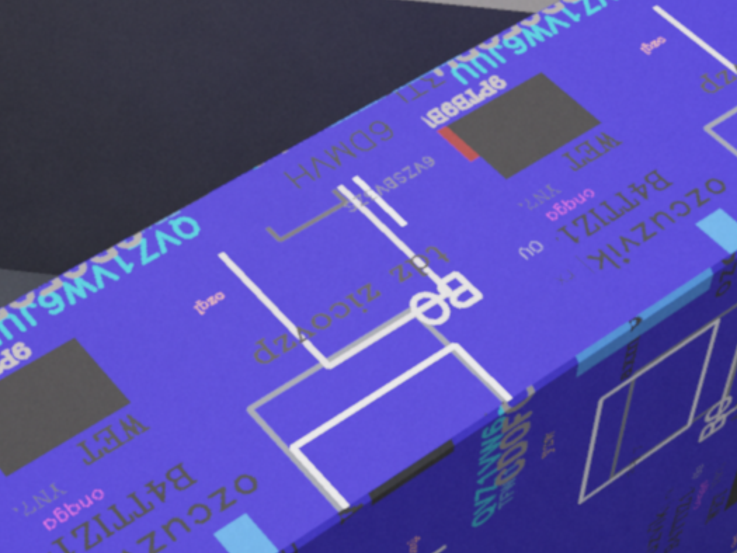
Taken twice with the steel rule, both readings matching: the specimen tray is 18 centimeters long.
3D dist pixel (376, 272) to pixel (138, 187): 22.6 centimeters
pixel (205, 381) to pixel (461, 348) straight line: 3.7 centimeters
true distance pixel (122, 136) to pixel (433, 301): 22.1 centimeters
